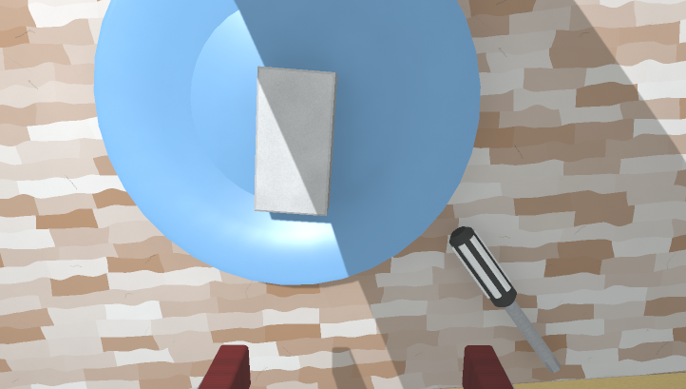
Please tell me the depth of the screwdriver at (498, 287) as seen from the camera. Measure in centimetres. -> Somewhere near 25.4cm.
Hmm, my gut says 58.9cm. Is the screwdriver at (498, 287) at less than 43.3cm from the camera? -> yes
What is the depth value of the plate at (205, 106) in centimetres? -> The depth is 24.9cm.
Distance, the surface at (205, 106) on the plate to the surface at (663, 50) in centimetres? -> ~25.9cm
